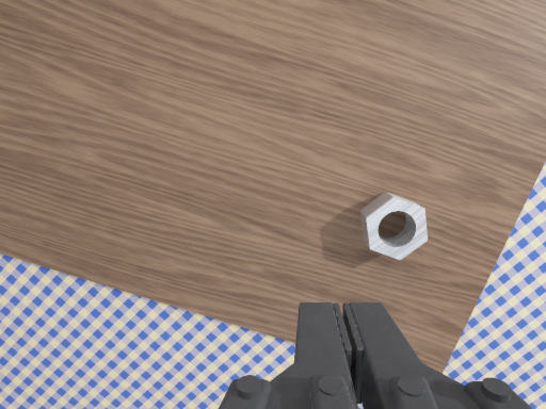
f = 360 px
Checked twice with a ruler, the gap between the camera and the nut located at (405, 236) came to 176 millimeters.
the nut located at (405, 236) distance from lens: 176 millimeters
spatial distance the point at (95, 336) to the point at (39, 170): 97 millimeters
